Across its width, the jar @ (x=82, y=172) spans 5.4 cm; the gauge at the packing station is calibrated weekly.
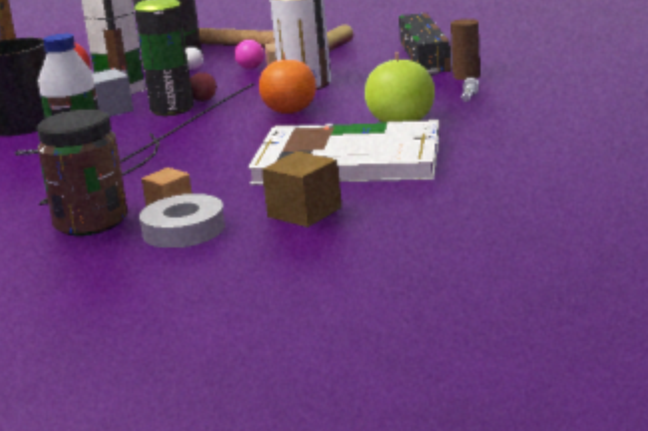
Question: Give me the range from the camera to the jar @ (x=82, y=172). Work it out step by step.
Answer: Physical size ≈ 5.4 cm (as stated)
Endpoints: (44, 179), (119, 166)
Size in the image = √((119 - 44)² + (179 - 166)²) = 76 px
Focal length ≈ 1010 px
Depth = focal length × physical size / size in the image = 1010 × 5.4 / 76 = 71.8 cm
